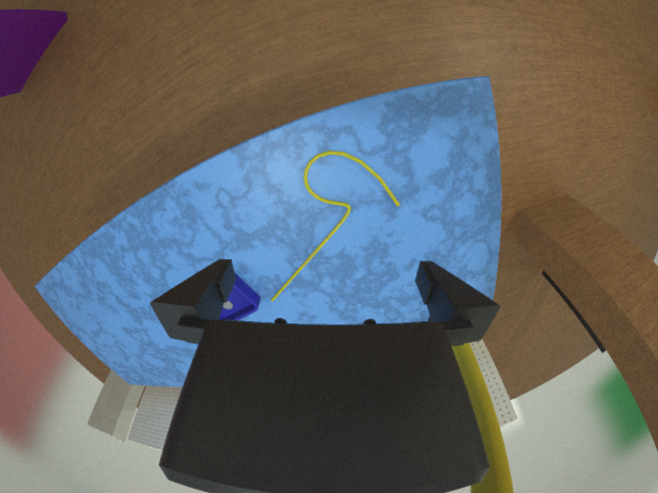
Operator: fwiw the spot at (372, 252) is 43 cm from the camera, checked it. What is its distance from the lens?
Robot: 43 cm
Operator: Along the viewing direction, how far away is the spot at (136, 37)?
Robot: 64.4 cm
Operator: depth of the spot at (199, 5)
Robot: 62.4 cm
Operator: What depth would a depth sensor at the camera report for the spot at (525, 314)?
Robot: 169.7 cm
